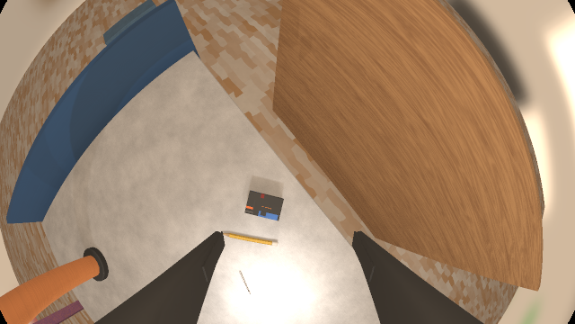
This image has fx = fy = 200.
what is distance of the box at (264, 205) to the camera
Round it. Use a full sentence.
The box at (264, 205) has a depth from the camera of 34 centimeters.
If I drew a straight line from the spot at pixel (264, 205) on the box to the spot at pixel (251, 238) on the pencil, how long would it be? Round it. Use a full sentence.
The Euclidean distance from the spot at pixel (264, 205) on the box to the spot at pixel (251, 238) on the pencil measures 8 centimeters.
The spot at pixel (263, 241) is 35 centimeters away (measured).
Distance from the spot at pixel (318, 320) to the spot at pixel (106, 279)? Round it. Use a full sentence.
In the real scene, the spot at pixel (106, 279) and the spot at pixel (318, 320) are separated by 53 centimeters, point to point.
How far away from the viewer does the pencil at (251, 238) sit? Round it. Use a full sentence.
The depth of the pencil at (251, 238) is 35 centimeters.
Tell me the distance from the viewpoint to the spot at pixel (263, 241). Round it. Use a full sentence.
The spot at pixel (263, 241) has a depth from the camera of 35 centimeters.
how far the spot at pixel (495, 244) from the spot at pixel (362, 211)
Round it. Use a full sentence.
As the crow flies, the spot at pixel (495, 244) to the spot at pixel (362, 211) is 82 centimeters.
